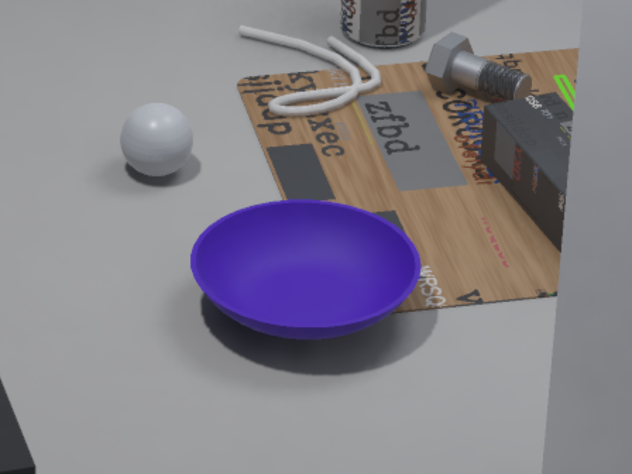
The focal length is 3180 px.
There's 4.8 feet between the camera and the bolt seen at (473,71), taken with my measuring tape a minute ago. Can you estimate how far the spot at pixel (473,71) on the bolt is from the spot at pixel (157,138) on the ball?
Straight line: 0.5 feet.
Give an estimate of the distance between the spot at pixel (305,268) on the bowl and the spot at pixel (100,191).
Straight line: 0.4 feet.
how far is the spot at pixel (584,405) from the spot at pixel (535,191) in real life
I get 0.7 feet.
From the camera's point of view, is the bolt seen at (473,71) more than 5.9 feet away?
no
